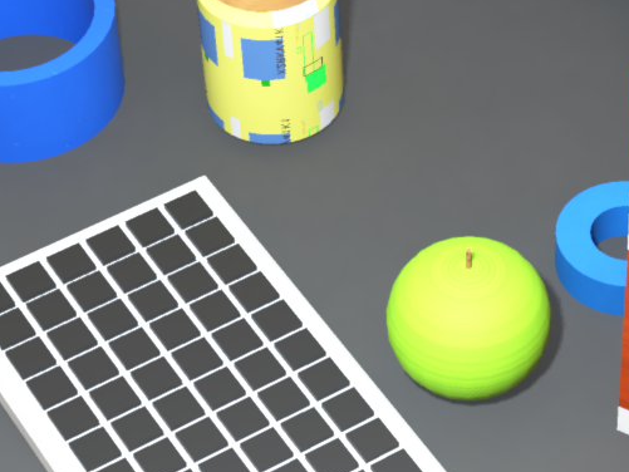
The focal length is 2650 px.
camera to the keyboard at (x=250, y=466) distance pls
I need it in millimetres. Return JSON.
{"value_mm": 1064}
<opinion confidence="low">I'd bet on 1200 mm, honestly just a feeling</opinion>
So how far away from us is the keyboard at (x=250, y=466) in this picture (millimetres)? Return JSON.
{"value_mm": 1064}
